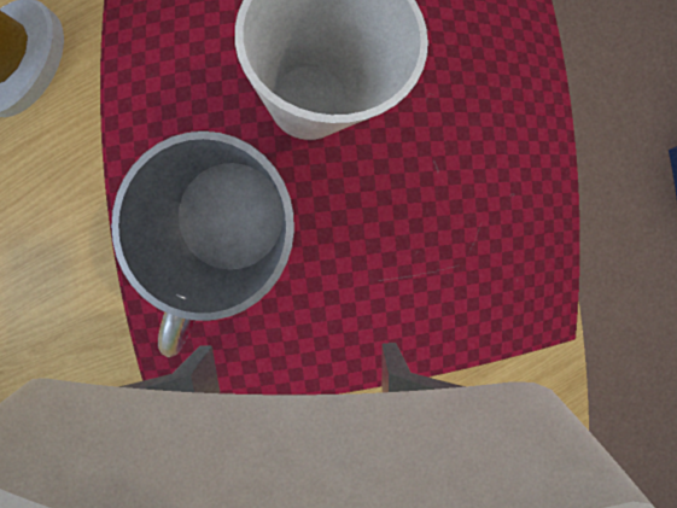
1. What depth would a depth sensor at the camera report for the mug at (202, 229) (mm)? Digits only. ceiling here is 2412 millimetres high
241
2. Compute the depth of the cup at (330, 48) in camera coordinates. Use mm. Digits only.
210
